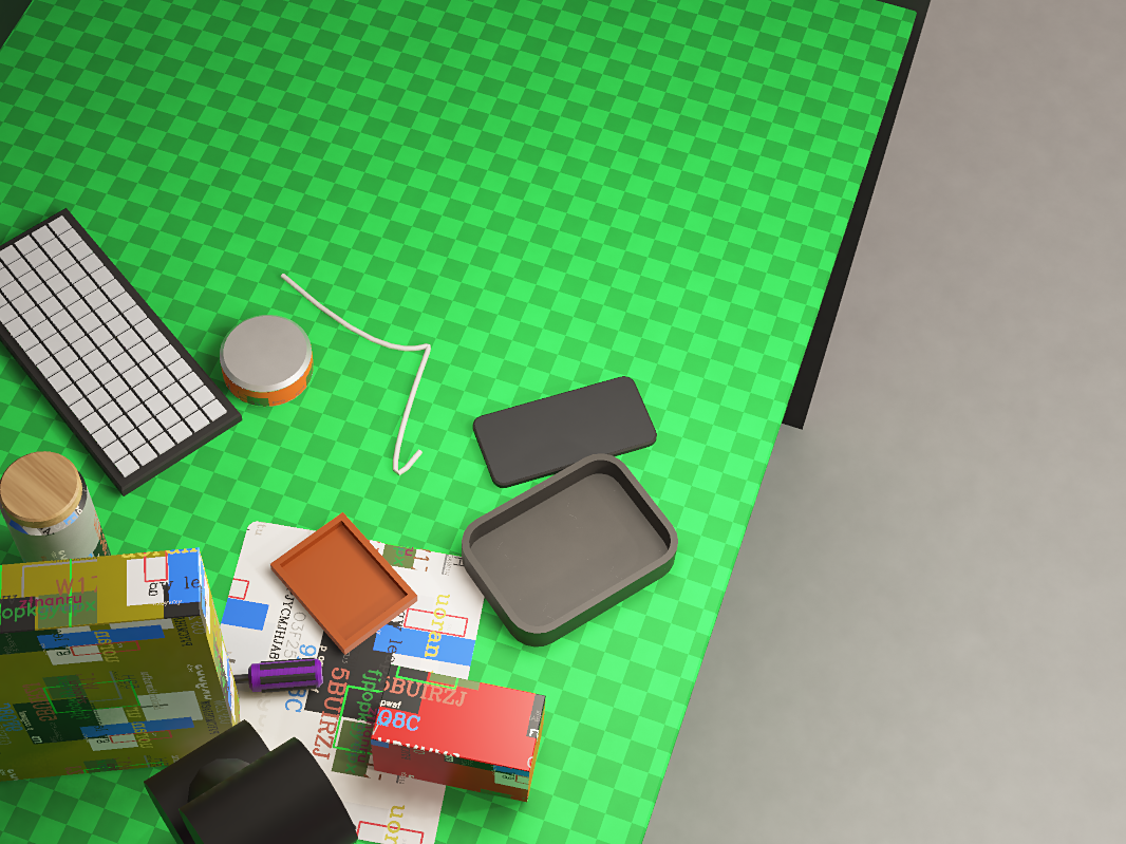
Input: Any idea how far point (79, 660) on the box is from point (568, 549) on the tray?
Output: ~0.48 m
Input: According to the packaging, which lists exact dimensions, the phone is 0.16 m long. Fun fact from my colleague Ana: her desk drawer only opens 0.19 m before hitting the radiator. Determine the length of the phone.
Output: 0.16 m
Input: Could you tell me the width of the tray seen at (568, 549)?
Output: ~0.18 m
